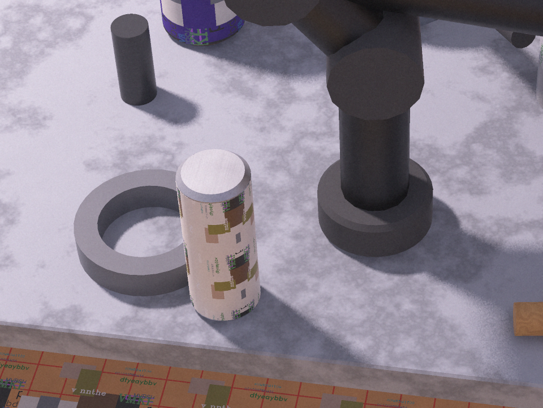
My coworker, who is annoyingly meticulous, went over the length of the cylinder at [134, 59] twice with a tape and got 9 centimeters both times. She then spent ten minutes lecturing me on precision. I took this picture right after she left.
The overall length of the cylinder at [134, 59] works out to 9 centimeters.
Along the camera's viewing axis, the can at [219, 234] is 137 centimeters out.
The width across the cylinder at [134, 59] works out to 3 centimeters.
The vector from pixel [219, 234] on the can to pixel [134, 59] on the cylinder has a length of 30 centimeters.
